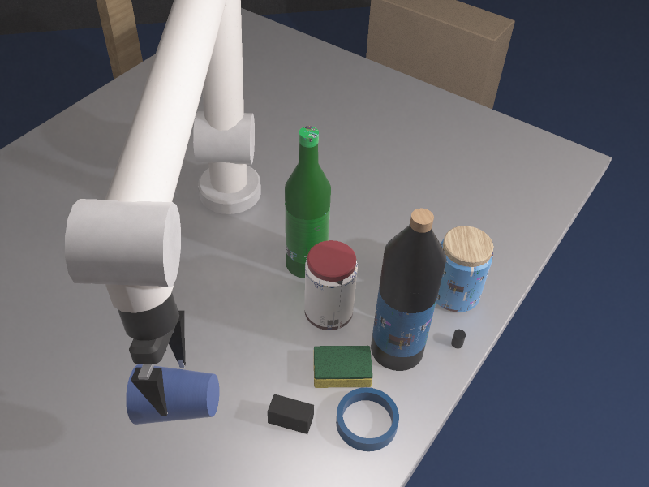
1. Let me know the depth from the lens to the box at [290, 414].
1.019 metres
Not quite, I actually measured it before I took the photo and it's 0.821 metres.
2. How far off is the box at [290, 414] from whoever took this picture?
0.821 metres
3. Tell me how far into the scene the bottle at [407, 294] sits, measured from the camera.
0.784 metres
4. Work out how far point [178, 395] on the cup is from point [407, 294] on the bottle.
0.274 metres
